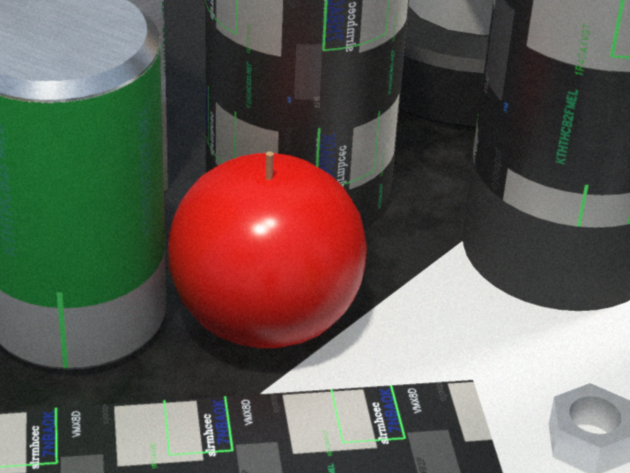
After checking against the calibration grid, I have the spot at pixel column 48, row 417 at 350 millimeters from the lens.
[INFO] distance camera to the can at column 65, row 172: 335 millimeters.
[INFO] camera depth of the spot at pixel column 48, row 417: 350 millimeters.
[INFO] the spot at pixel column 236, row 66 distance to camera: 390 millimeters.
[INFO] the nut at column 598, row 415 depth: 367 millimeters.
